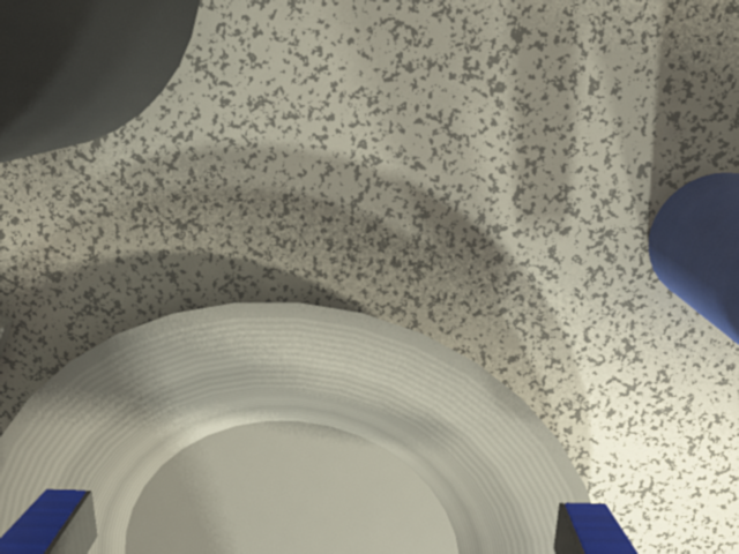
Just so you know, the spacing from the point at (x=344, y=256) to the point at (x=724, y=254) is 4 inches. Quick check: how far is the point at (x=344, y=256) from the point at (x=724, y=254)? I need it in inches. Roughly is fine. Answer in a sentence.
The stated value is 4 inches.

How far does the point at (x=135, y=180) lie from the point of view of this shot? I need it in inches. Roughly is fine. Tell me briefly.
8 inches from the camera.

